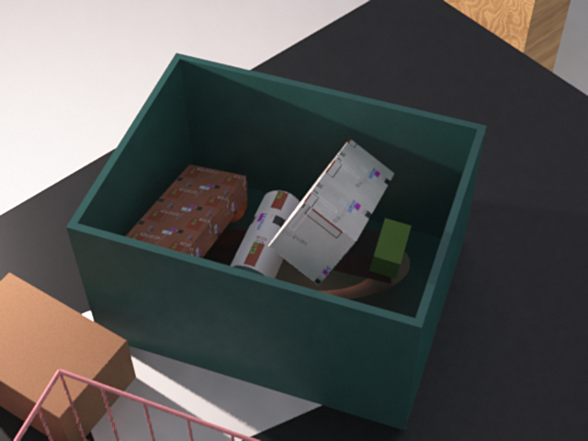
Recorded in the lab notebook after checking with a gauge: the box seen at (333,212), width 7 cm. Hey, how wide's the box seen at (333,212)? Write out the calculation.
True size = 7.0 cm, as given
There's nothing to calculate: the width is 7.0 cm.
